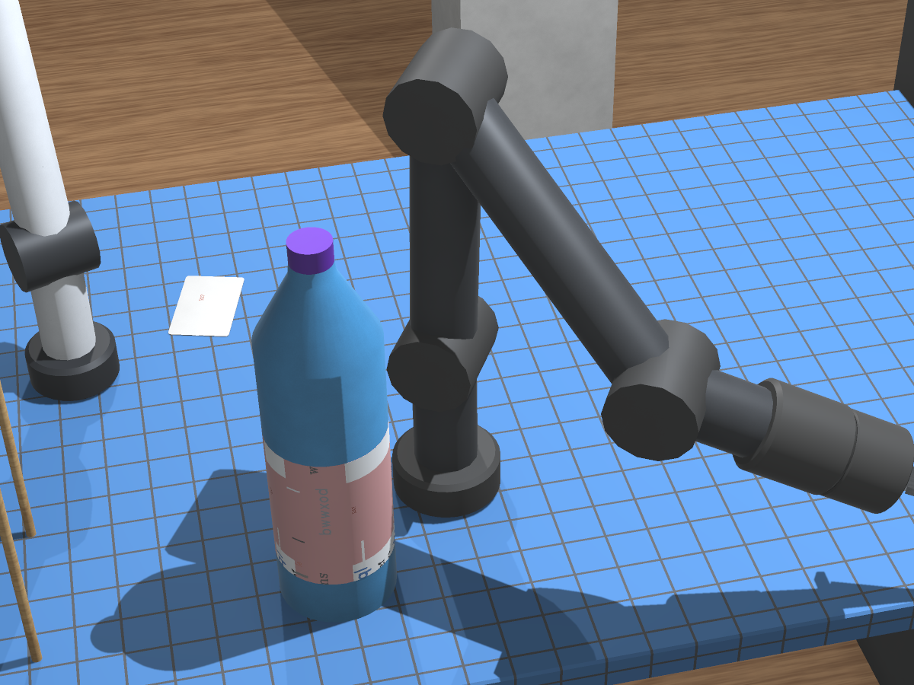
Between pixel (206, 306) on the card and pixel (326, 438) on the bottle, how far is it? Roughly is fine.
44 centimeters.
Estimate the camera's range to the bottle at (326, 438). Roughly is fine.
117 centimeters.
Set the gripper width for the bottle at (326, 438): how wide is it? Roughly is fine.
9 centimeters.
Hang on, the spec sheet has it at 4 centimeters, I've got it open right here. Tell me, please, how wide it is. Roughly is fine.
4 centimeters.
